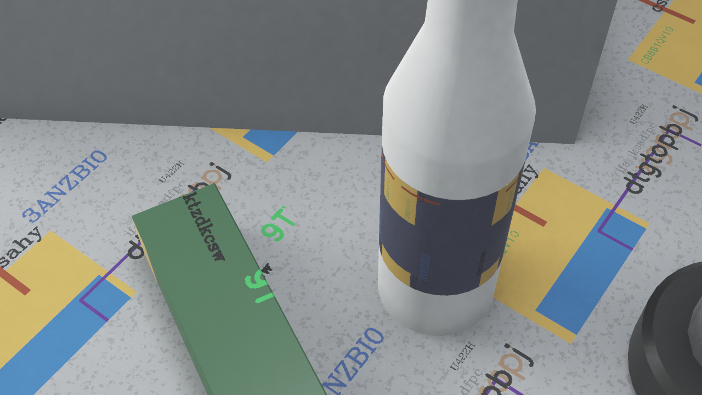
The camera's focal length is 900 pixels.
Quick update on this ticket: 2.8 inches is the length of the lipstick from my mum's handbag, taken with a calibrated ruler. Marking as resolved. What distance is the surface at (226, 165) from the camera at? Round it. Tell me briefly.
The surface at (226, 165) sits 20 inches from the camera.
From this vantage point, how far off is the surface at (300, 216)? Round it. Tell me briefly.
The distance from the camera to the surface at (300, 216) is 19 inches.
